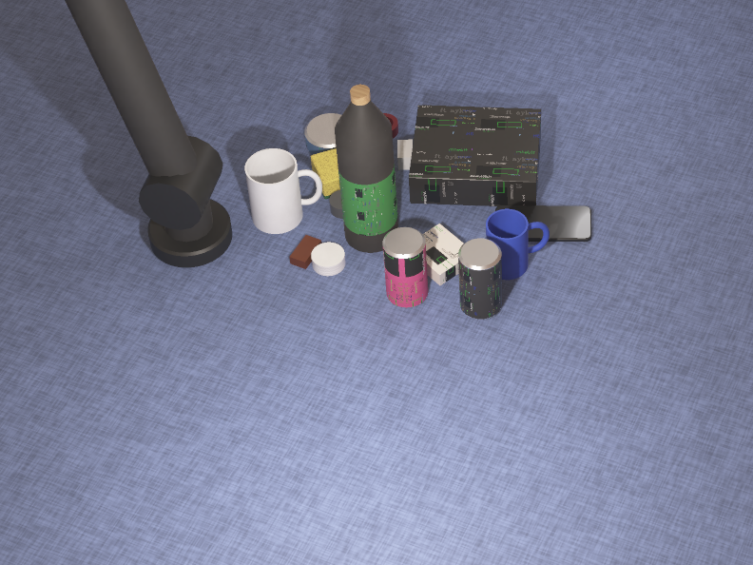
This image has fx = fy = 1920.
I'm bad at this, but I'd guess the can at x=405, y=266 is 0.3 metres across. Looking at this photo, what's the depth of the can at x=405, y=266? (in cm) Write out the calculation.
Actual size ~ 6.4 cm
Opposite edges: (385, 268), (426, 266)
Apparent size = sqrt((426 - 385)**2 + (268 - 266)**2) = 41 px
Depth = focal length * actual size / apparent size = 1920 * 6.4 / 41 = 299.7 cm
